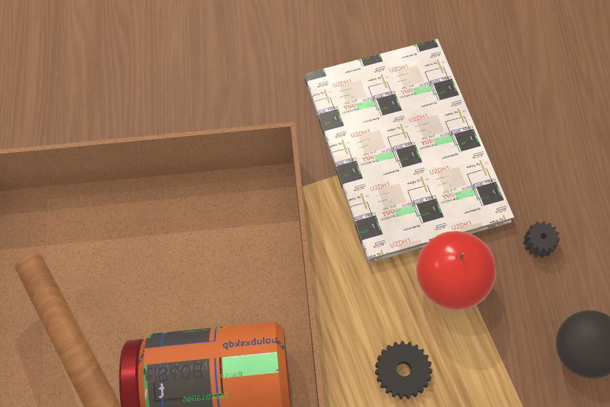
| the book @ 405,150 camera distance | 81.1 cm |
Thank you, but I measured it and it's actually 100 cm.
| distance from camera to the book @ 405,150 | 100 cm |
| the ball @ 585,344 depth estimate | 85.1 cm |
